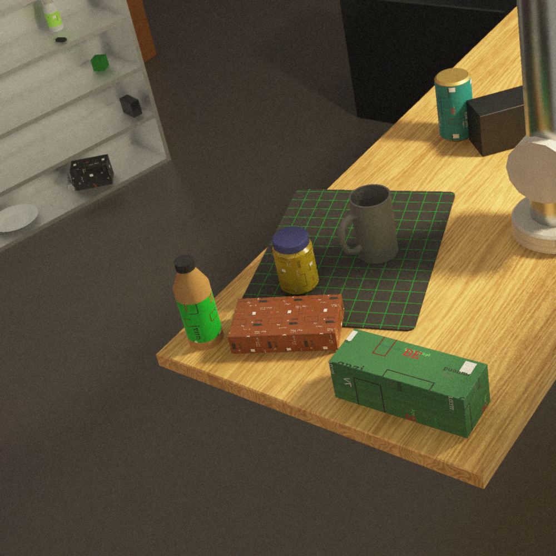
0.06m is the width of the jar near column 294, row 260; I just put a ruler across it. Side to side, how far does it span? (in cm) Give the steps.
Physical size: about 6.0 cm (your figure)
Answer: 6.0 cm
